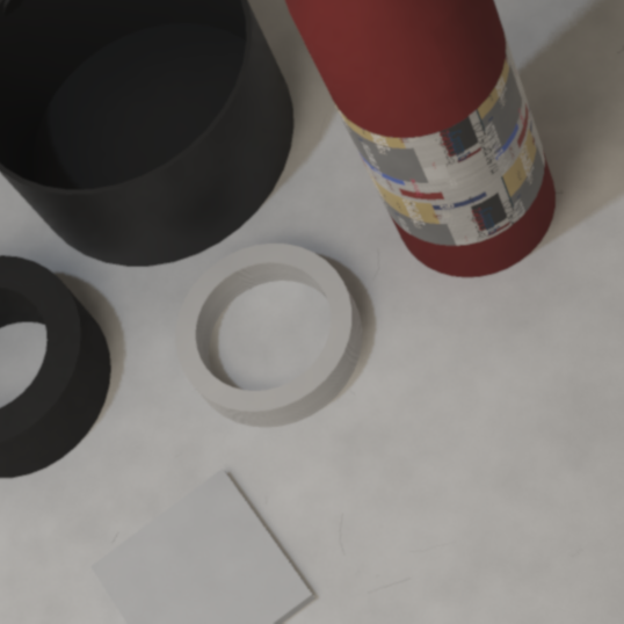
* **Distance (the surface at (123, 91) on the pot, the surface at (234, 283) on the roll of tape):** 16.2 cm
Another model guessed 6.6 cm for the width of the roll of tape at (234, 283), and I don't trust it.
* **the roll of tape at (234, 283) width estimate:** 9.7 cm
